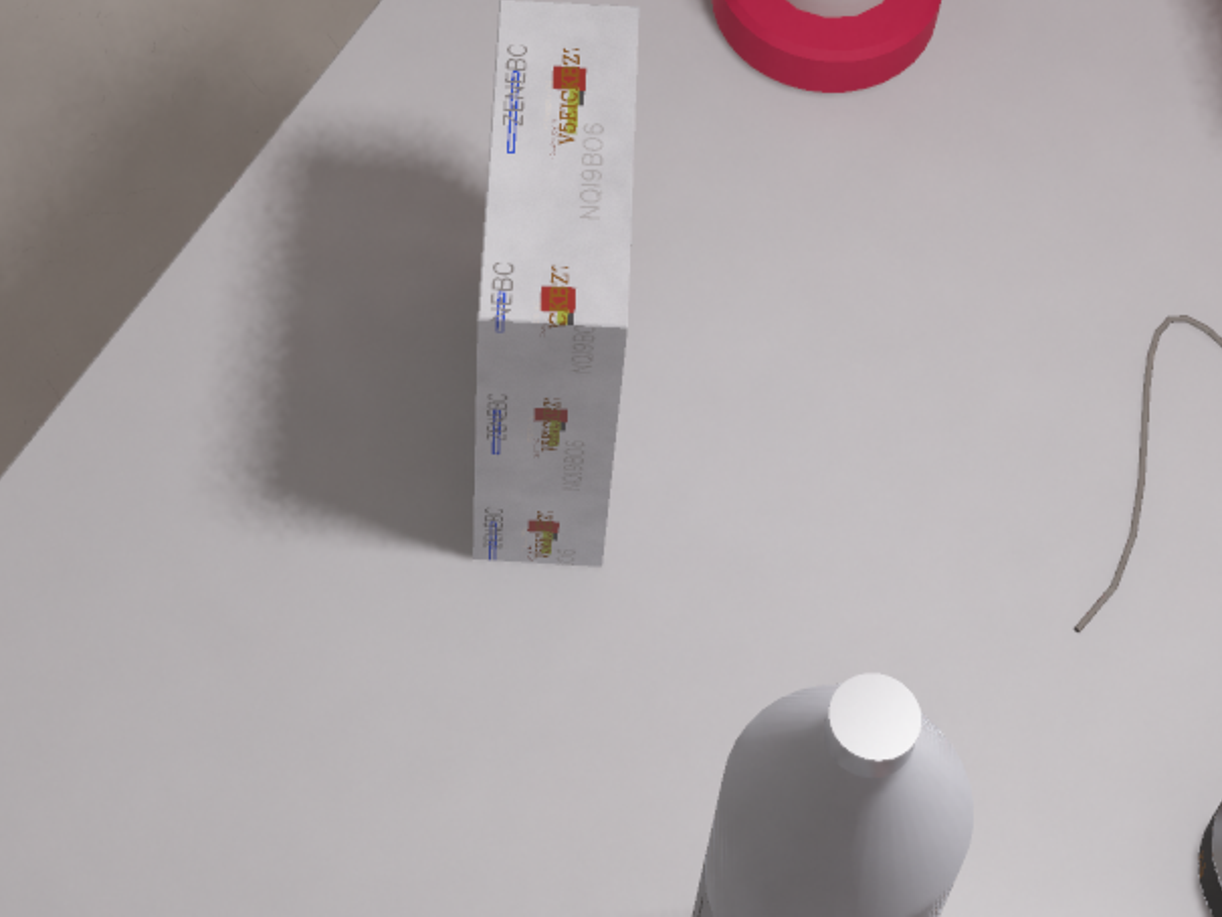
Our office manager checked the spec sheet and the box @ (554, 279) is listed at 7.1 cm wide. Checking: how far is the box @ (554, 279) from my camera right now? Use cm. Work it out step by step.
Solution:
True size ≈ 7.1 cm (your figure)
Edges: (482, 278), (627, 287)
Apparent size = √((627 − 482)² + (287 − 278)²) = 145 px
Focal length ≈ 2920 px
Depth = focal length × true size / apparent size = 2920 × 7.1 / 145 = 143.0 cm
